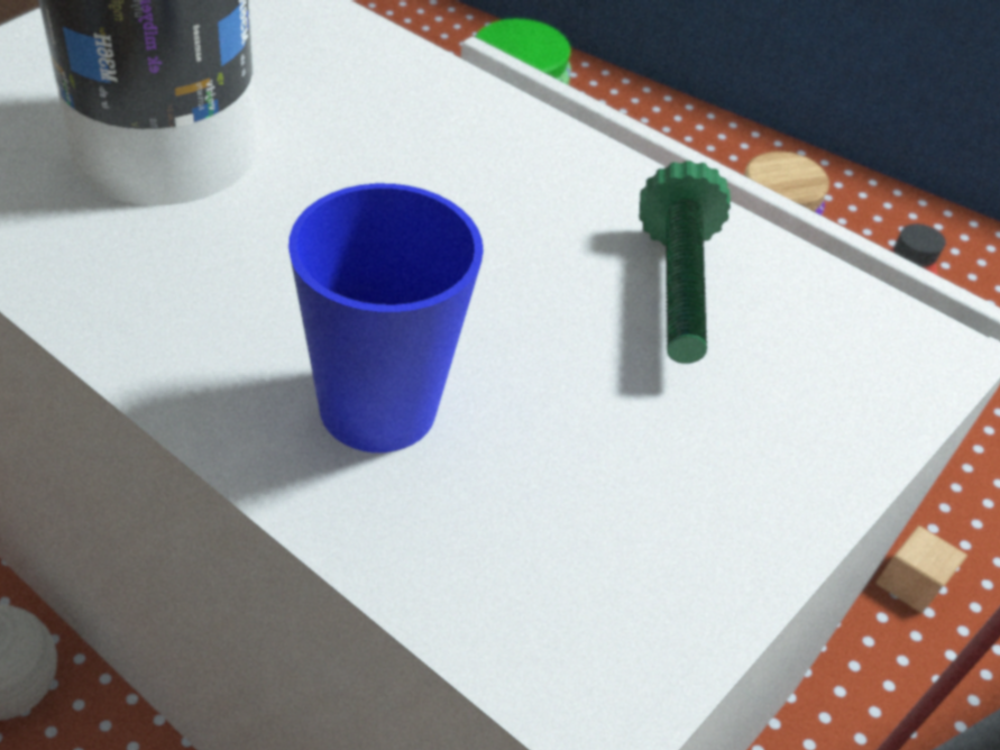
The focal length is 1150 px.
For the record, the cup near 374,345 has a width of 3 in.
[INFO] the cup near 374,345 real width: 3 in.
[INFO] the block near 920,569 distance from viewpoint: 37.8 in.
